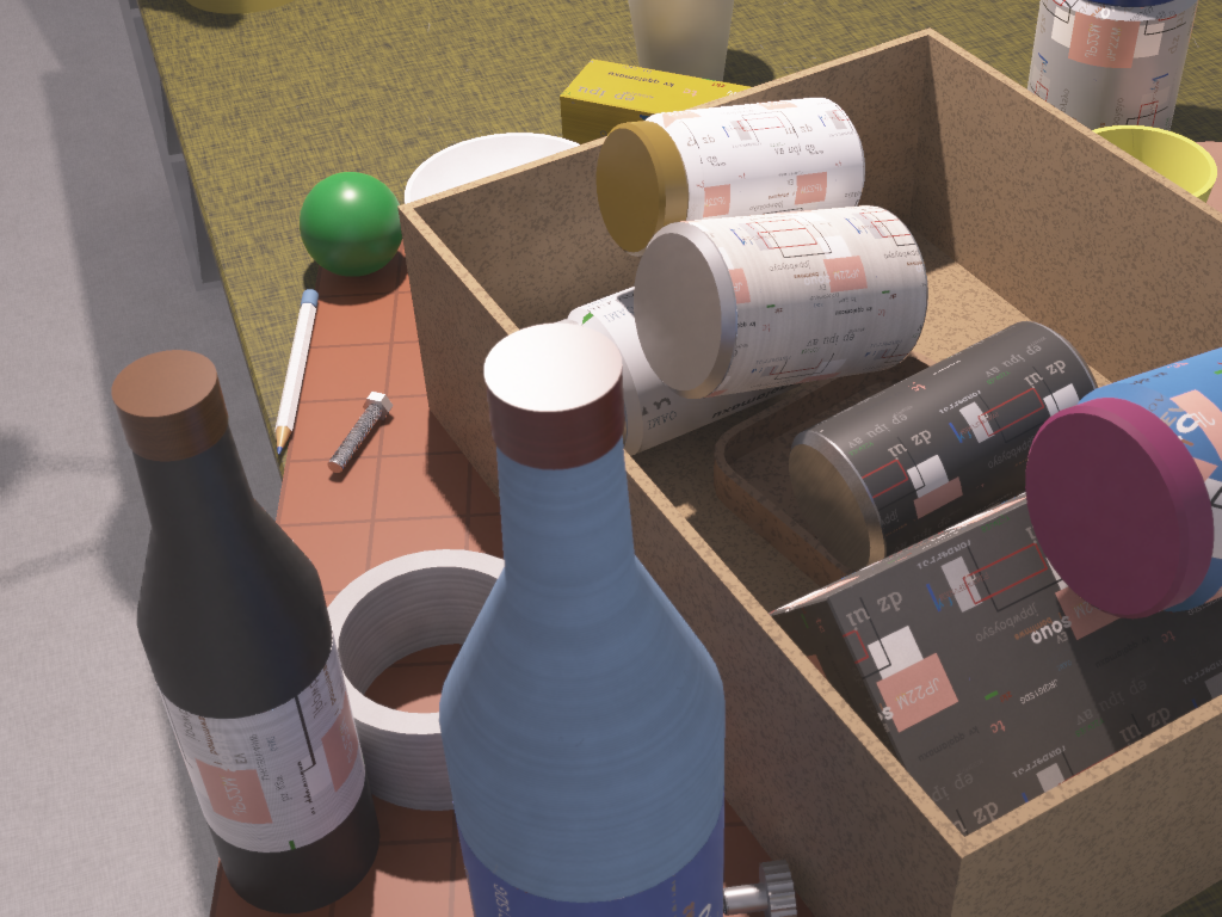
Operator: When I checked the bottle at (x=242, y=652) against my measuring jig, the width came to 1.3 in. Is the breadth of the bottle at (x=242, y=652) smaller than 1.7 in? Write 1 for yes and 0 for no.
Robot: 1
